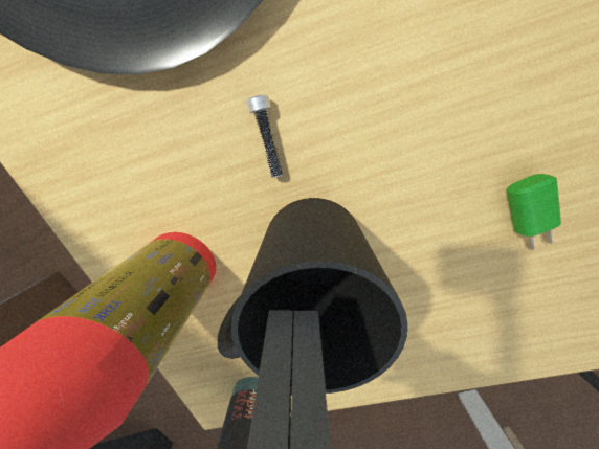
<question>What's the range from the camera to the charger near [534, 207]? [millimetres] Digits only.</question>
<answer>170</answer>
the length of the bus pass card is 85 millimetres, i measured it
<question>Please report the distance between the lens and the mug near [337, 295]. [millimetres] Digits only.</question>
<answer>191</answer>
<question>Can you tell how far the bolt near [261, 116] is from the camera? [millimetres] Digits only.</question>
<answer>160</answer>
